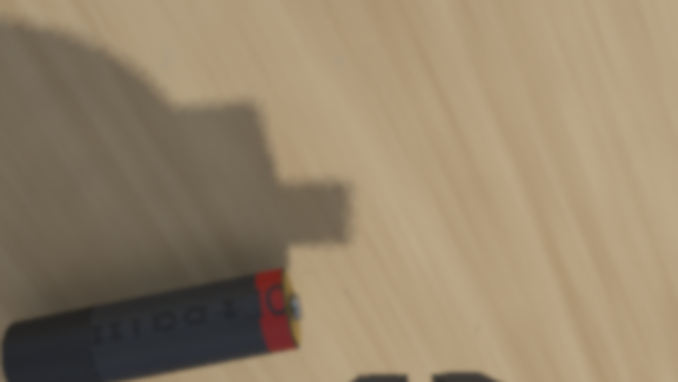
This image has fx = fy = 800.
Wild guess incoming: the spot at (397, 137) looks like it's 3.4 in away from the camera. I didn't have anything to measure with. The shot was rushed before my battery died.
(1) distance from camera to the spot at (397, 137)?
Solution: Somewhere near 5.4 in.
